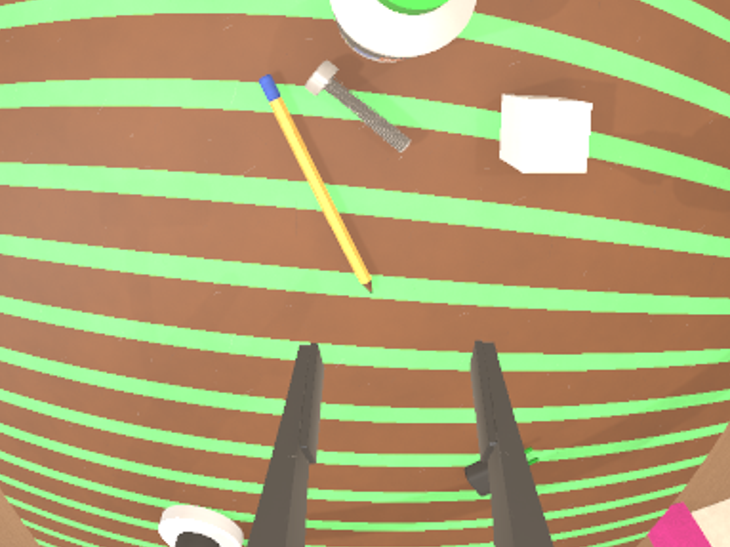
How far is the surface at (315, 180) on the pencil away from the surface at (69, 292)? 0.205 meters.
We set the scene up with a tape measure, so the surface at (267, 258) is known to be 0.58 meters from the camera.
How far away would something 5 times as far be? 2.9 meters.
